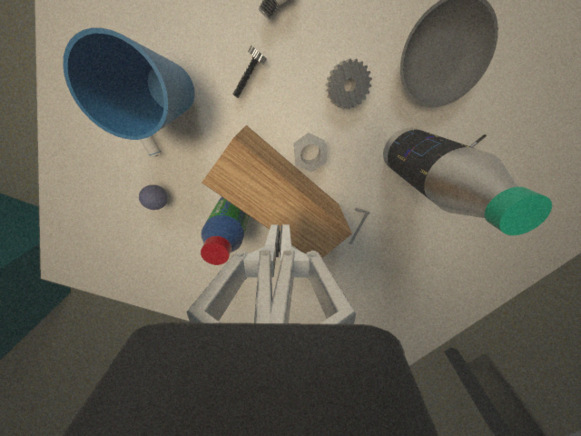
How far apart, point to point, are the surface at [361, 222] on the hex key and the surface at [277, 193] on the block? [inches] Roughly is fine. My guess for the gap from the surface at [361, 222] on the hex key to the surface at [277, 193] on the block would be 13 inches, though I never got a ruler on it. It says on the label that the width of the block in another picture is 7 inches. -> 6
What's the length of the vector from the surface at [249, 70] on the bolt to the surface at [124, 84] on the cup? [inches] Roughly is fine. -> 5
